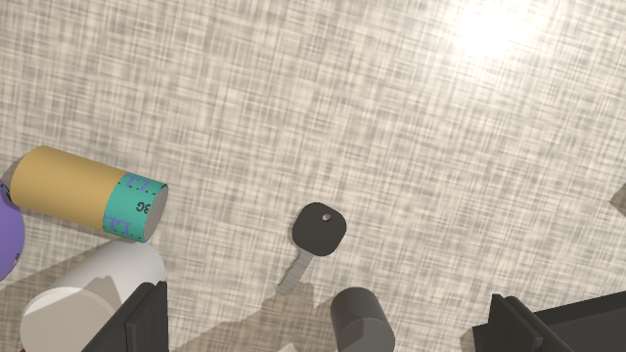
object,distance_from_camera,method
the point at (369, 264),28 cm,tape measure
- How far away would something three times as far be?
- 84 cm
